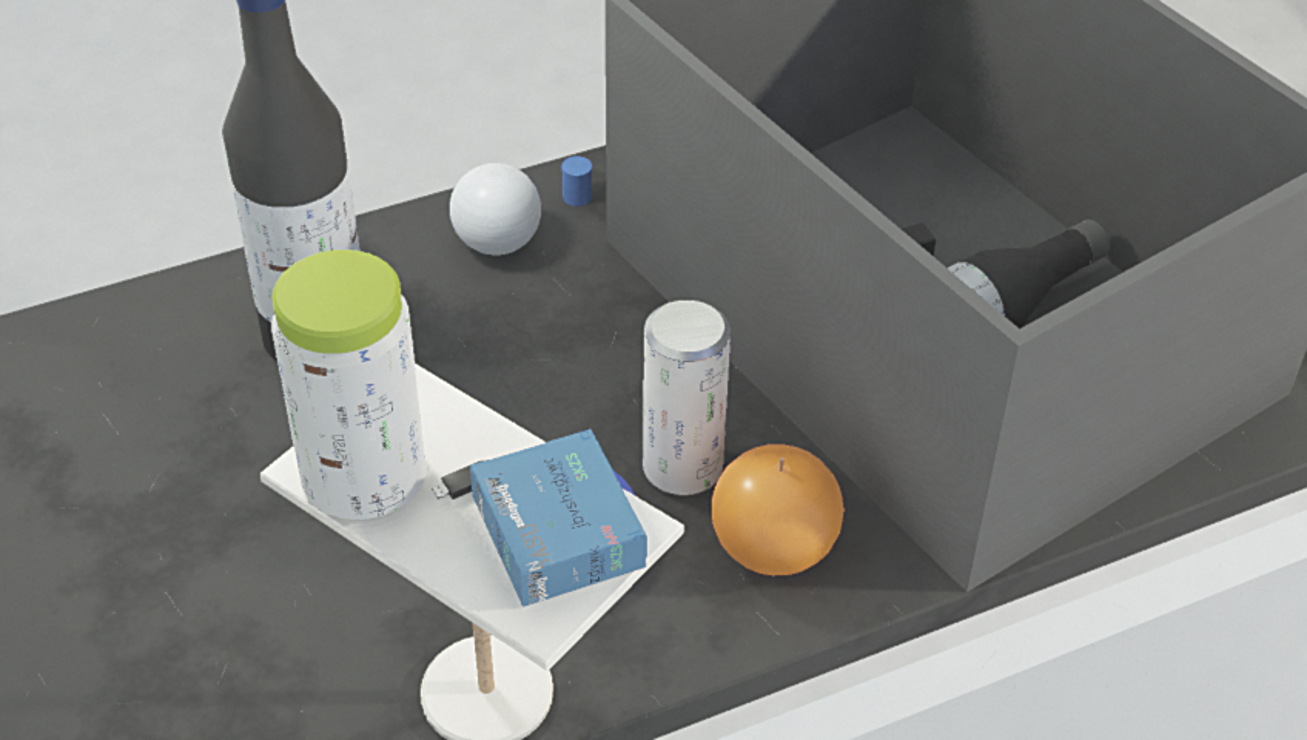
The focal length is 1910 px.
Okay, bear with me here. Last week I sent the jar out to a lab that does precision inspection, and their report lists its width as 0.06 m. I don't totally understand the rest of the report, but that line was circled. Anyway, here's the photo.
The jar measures 0.06 m across.
